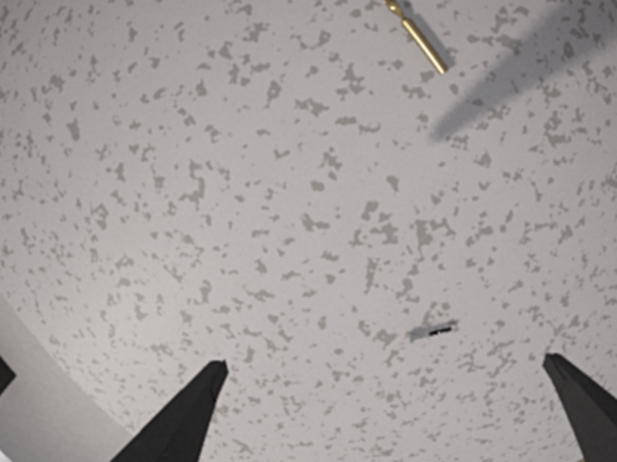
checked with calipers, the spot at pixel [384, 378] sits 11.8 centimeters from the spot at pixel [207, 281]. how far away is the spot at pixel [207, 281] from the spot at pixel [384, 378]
11.8 centimeters
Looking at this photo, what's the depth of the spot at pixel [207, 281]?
17.8 centimeters
